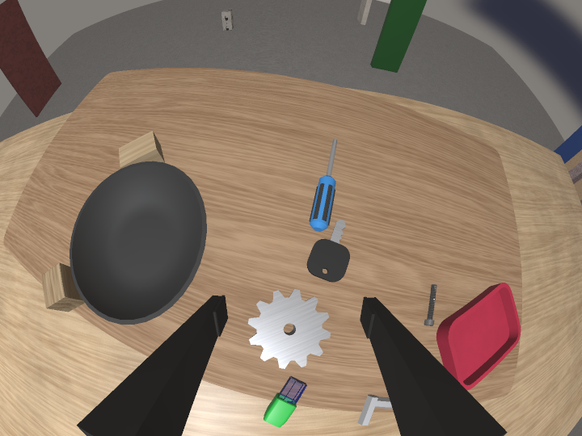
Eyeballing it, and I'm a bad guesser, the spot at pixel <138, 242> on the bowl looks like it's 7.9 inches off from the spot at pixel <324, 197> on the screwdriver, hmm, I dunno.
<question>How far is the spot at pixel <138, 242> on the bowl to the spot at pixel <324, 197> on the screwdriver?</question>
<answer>about 5.6 inches</answer>
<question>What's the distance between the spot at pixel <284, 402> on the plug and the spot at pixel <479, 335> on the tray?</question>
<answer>about 6.5 inches</answer>
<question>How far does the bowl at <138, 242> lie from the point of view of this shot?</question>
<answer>about 6.1 inches</answer>
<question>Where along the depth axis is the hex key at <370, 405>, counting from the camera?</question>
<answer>about 4.6 inches</answer>
